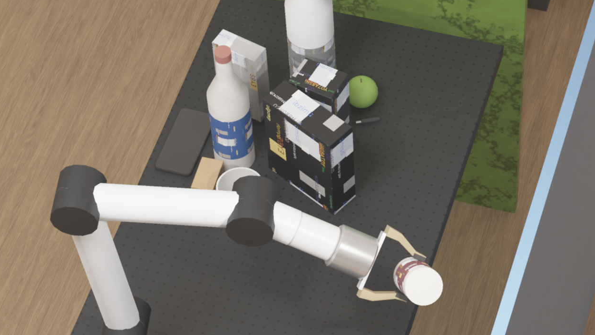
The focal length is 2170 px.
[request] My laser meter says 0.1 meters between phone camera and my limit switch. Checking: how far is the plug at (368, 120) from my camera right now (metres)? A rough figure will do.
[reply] ~4.1 meters
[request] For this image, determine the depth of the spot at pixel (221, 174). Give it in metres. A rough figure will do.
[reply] ~4 meters
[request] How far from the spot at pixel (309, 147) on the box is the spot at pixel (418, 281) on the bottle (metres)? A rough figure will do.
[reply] ~0.6 meters
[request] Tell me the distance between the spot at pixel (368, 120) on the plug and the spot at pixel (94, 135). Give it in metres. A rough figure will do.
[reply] ~1.1 meters
